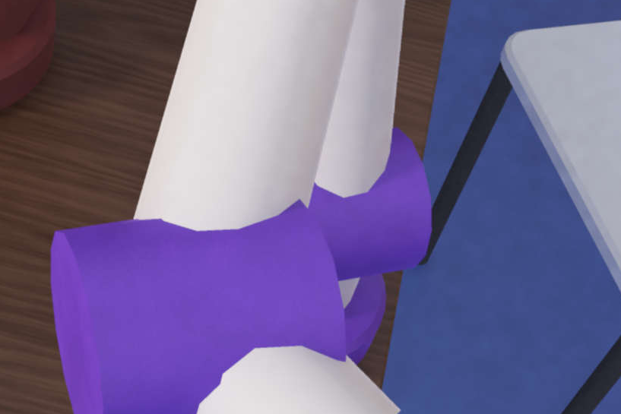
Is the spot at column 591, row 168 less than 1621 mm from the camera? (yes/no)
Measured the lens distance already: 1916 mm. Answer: No.
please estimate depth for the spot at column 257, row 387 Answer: 521 mm.
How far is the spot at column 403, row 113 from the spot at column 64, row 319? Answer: 579 mm.
